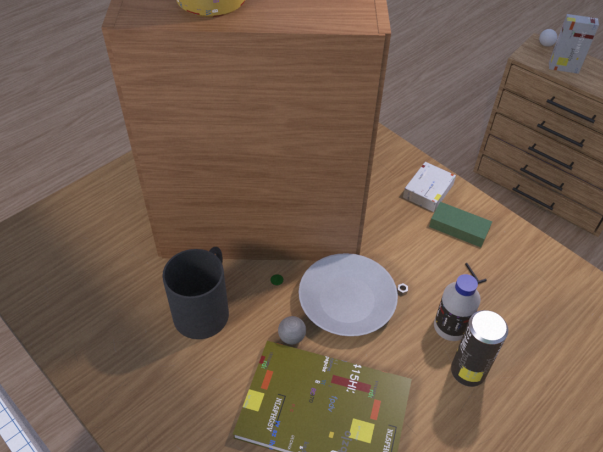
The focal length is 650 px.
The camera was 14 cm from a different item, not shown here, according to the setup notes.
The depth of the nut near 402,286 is 107.1 cm.
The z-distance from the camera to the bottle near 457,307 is 94.8 cm.
